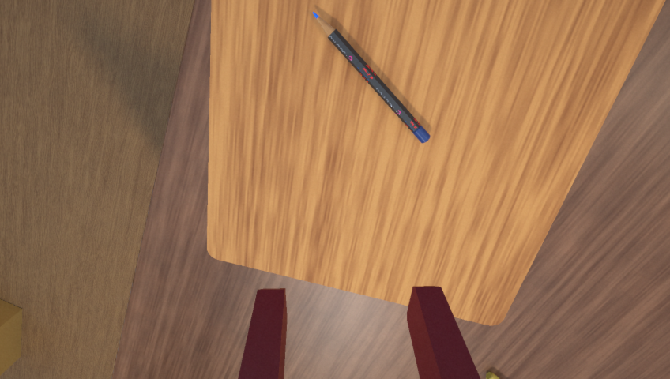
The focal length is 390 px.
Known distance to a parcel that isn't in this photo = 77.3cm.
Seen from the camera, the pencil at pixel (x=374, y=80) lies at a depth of 32cm.
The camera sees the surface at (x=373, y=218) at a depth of 38.7cm.
